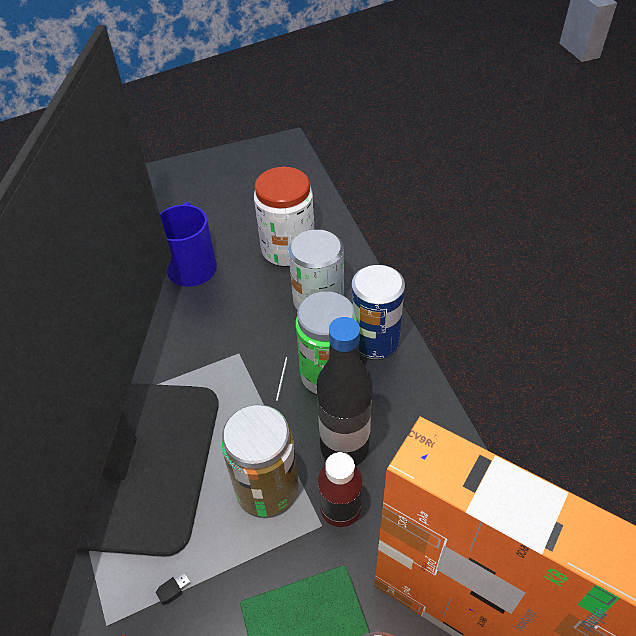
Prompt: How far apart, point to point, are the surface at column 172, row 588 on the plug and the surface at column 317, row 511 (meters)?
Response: roughly 0.177 metres

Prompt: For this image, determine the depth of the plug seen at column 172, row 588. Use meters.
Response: roughly 0.693 metres

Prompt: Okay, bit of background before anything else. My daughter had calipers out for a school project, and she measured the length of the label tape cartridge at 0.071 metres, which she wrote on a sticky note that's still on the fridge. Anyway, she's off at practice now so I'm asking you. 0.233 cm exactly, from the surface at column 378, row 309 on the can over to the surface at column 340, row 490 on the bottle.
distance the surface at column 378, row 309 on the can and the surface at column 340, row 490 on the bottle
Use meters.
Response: About 0.233 metres, going by the photo. Is 0.233 cm a typo?

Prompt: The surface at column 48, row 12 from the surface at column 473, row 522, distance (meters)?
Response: roughly 2.979 metres

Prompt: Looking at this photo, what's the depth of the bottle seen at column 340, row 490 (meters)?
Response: roughly 0.679 metres

